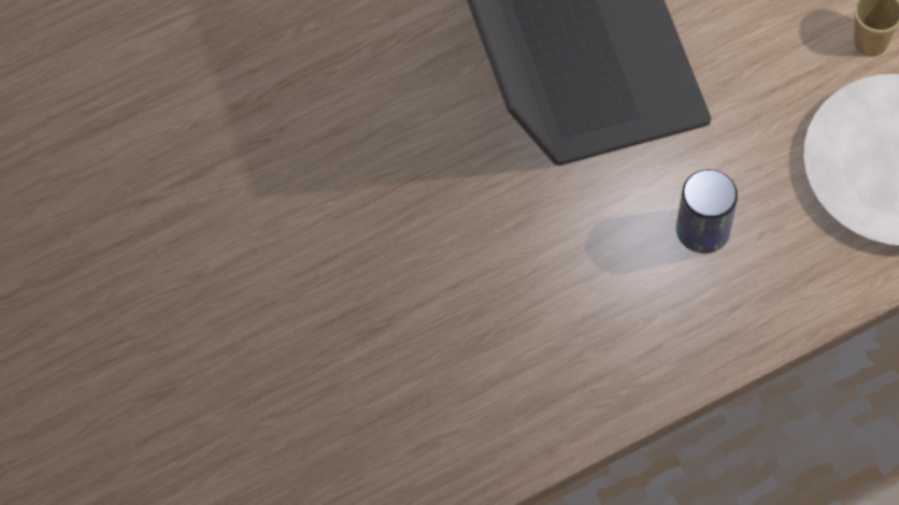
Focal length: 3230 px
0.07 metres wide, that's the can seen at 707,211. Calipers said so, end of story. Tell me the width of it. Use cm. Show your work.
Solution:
True size = 7.0 cm (from the question)
No estimate is needed, so the answer is 7.0 cm.
